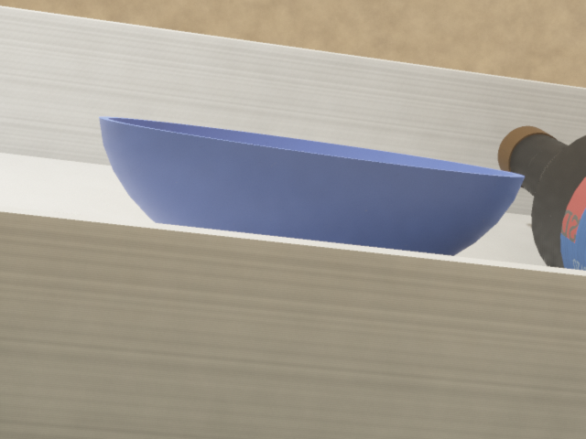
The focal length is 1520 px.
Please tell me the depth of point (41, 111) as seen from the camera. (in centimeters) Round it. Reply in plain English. About 76 cm.
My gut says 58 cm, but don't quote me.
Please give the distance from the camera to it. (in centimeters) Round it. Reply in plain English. I'd estimate 76 cm.
